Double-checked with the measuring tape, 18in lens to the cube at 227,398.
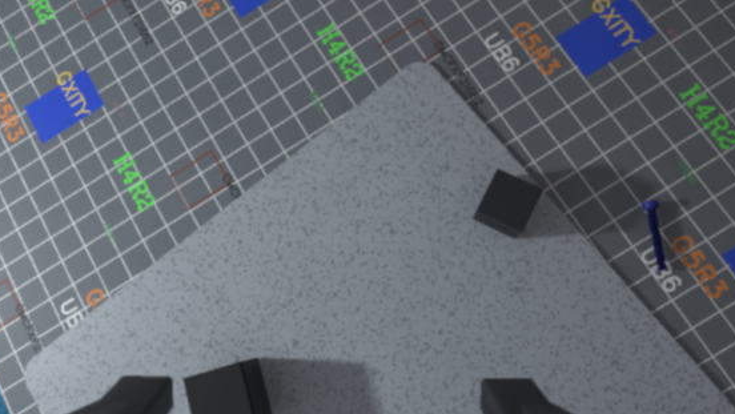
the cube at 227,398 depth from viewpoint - 18in.
